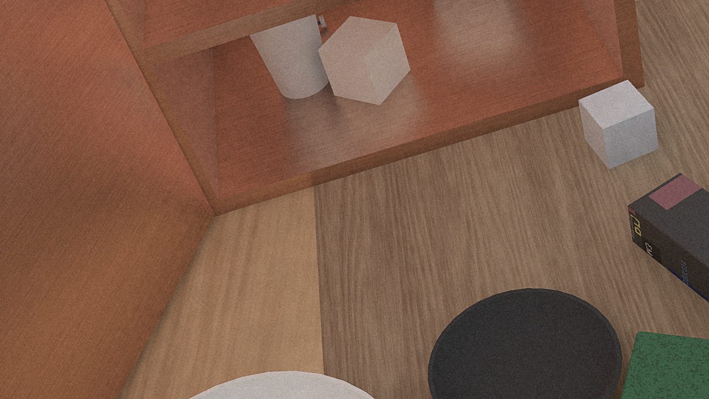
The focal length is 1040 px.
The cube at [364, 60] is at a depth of 86 cm.
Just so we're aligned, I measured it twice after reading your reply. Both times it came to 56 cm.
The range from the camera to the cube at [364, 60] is 56 cm.
